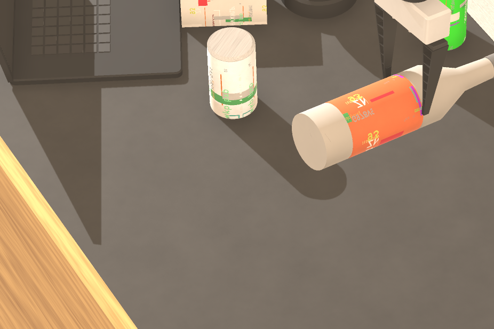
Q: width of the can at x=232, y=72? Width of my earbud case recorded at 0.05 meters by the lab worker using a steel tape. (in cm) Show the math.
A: Depth ≈ 379.2 cm
Edge pixels: (208, 74), (256, 72)
Apparent size = √((256 - 208)² + (74 - 72)²) = 48 px
Focal length ≈ 2770 px
True size = depth × apparent size / focal length = 379.2 × 48 / 2770 = 6.6 cm
